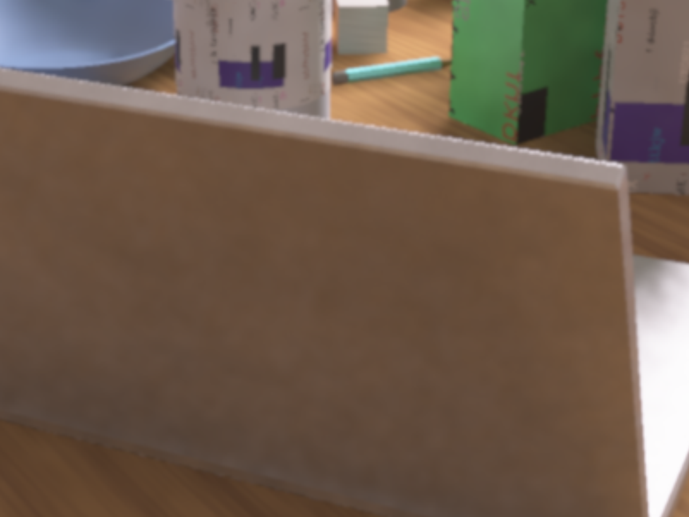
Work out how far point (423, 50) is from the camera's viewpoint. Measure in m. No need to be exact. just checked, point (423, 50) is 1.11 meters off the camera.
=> 1.11 meters.
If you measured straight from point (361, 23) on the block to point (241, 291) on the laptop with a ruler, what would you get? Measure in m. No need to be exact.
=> Approximately 0.6 meters.
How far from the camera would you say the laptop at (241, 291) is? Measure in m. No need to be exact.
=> Approximately 0.52 meters.
